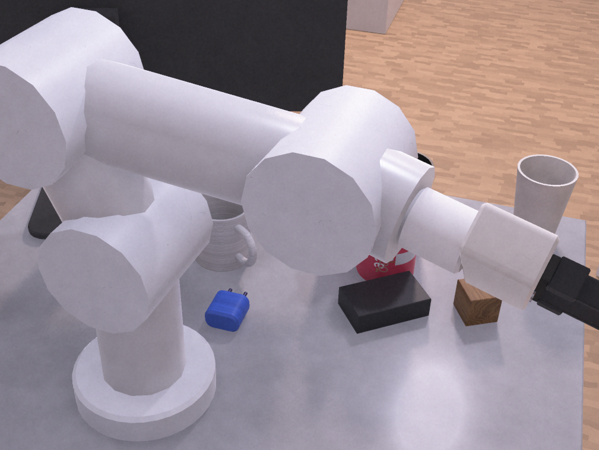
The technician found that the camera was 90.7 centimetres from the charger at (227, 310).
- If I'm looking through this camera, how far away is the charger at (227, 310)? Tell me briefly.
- 90.7 centimetres from the camera.
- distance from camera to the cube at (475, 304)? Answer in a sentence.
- It's 91.6 centimetres away.
